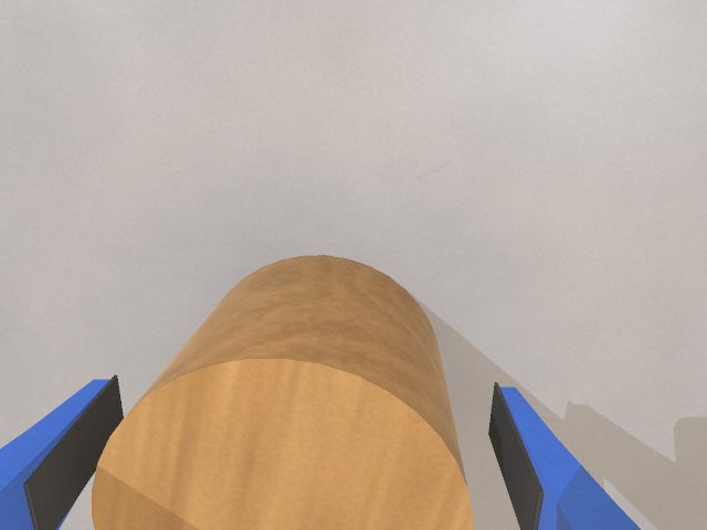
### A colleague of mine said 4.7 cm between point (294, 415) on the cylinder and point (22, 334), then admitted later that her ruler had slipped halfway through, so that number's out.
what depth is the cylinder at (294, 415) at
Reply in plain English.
The cylinder at (294, 415) sits about 8.1 cm away.

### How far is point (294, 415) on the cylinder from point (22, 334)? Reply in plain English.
It comes to 9.7 cm.

